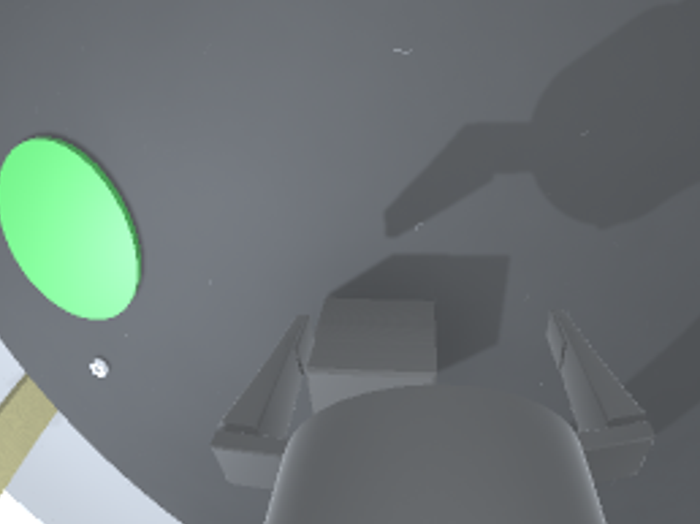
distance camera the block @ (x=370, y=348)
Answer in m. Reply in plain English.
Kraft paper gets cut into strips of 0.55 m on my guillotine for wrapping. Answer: Around 0.168 m.
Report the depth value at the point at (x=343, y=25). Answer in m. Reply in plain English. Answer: It's 0.142 m away.
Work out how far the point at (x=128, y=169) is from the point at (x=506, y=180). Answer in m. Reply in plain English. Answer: Around 0.158 m, point to point.
